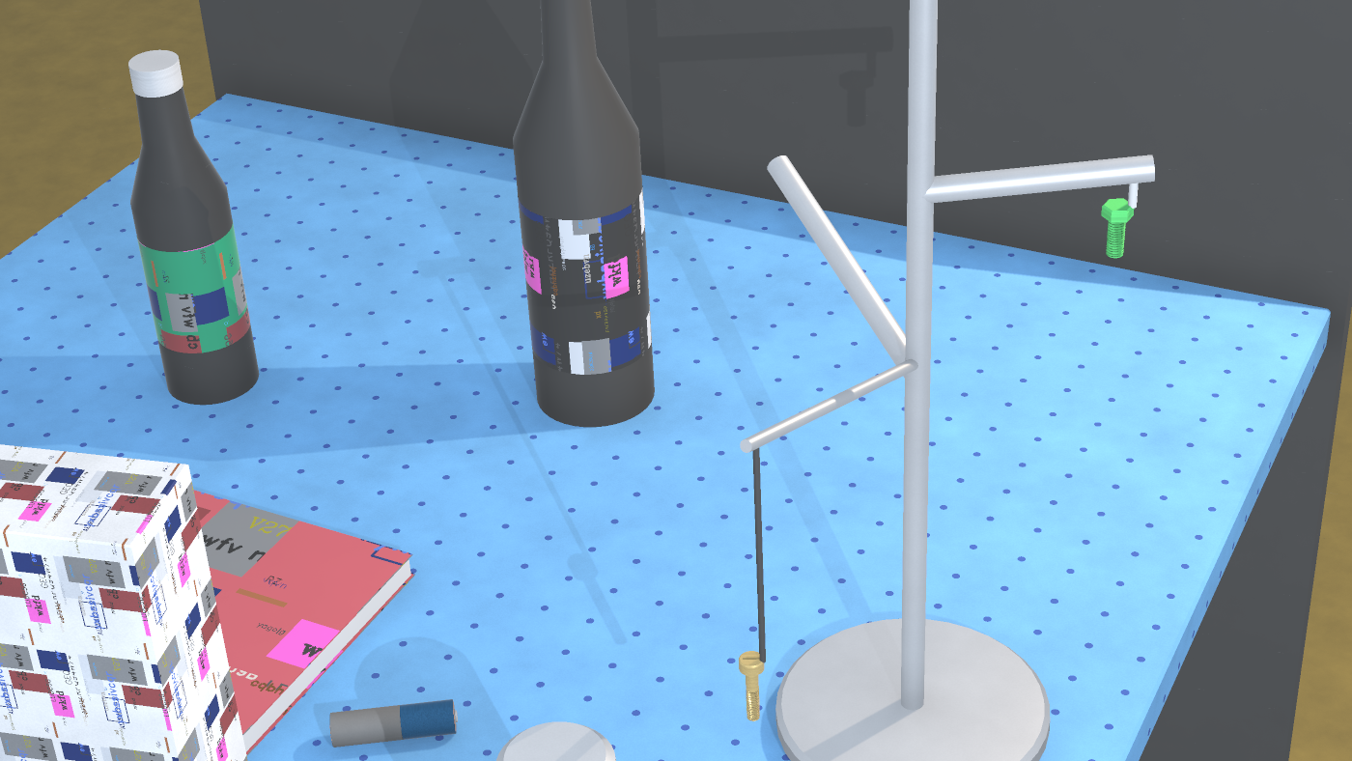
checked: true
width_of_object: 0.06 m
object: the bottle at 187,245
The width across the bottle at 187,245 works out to 0.06 m.
